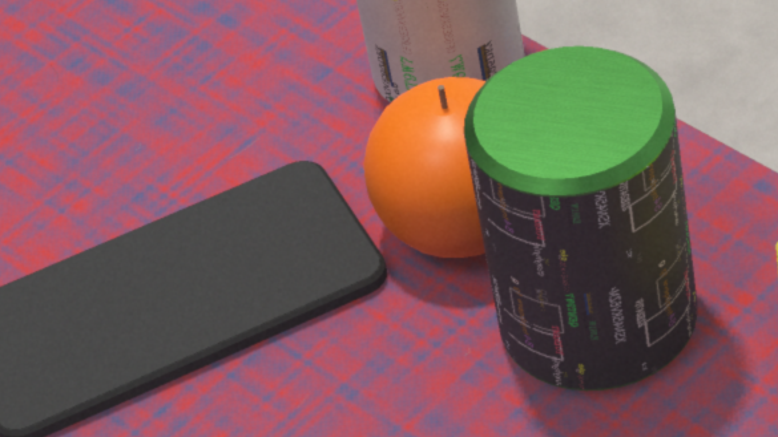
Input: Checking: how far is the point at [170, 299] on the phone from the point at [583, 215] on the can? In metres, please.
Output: 0.195m
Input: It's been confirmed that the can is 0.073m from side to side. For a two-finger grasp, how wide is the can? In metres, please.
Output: 0.073m
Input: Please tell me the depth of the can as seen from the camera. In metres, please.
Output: 1.077m
